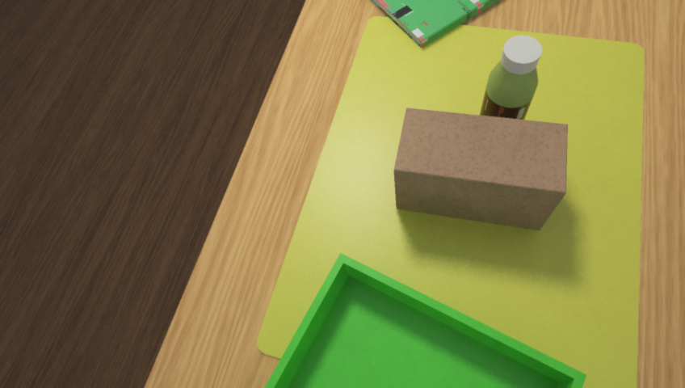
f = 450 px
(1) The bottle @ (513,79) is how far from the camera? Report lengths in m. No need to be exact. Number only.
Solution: 0.38
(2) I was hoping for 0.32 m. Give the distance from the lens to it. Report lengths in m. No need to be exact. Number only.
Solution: 0.38
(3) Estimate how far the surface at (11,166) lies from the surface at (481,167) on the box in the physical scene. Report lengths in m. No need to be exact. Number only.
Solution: 1.87
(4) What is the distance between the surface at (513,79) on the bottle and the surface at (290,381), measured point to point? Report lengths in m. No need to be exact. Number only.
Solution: 0.32
